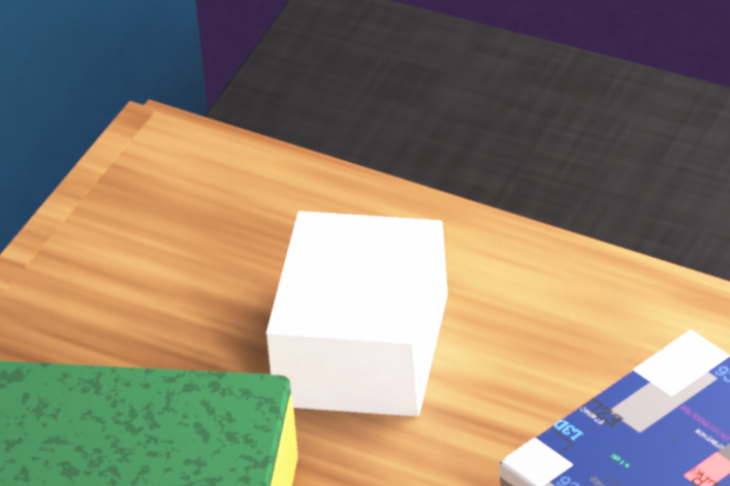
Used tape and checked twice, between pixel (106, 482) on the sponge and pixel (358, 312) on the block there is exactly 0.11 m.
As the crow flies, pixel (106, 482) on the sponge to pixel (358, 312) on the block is 0.11 m.
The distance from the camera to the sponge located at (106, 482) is 1.88 m.
